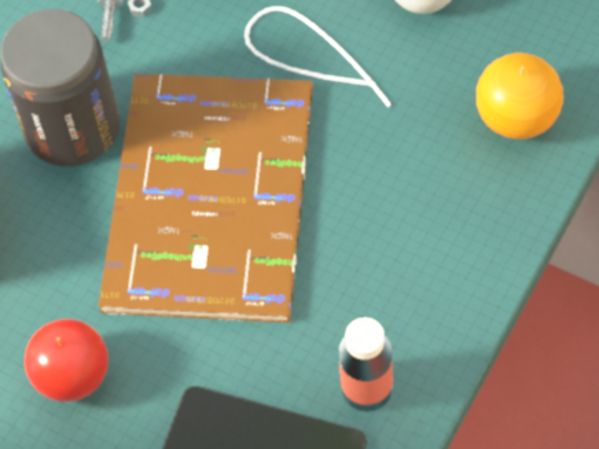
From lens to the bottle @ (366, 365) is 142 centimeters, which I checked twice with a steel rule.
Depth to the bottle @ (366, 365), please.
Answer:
142 centimeters
